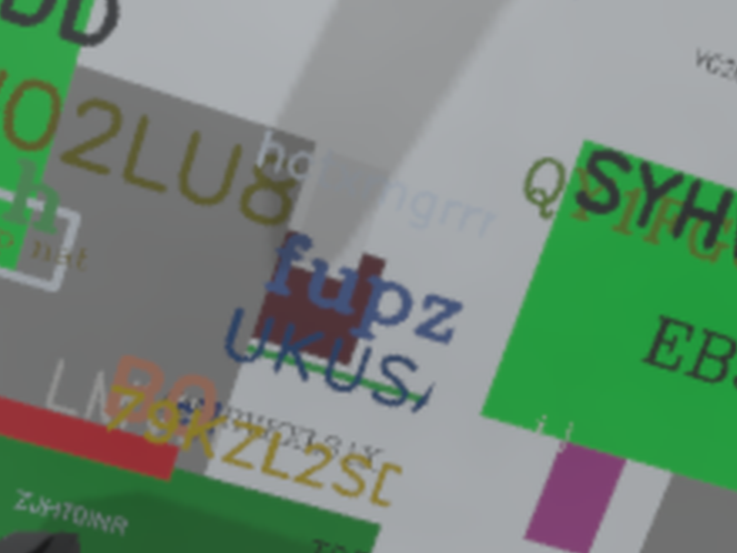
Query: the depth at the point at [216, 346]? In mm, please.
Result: 162 mm.
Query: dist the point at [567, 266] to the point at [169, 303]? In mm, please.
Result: 45 mm.
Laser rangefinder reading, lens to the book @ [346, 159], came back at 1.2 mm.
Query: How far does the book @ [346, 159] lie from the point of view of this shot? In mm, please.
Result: That 1.2 mm doesn't fit this picture. I'd estimate 155 mm.
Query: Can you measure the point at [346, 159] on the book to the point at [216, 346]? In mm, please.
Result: 26 mm.
